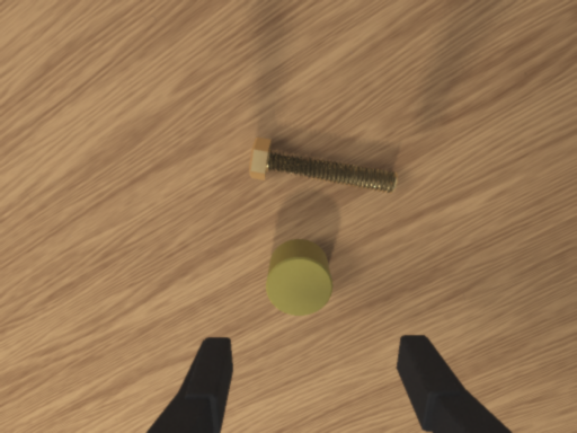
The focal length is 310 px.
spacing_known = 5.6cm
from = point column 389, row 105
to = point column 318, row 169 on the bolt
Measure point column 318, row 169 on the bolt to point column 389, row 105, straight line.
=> 5.6cm
